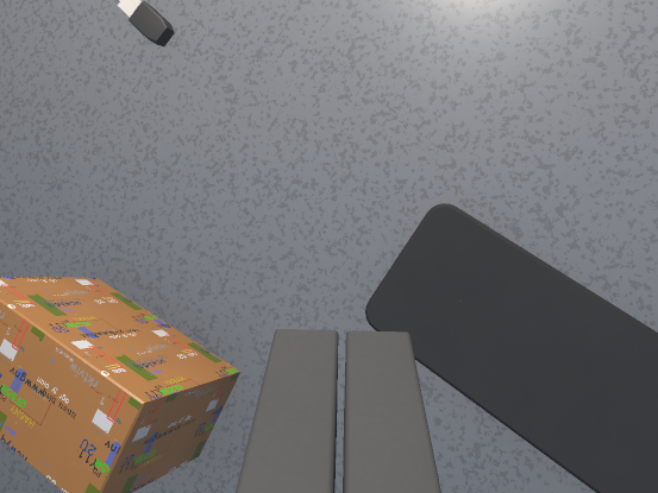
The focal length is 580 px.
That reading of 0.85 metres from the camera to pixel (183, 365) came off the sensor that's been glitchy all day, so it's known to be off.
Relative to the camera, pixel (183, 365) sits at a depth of 0.295 metres.
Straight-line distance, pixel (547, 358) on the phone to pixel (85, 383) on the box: 0.206 metres.
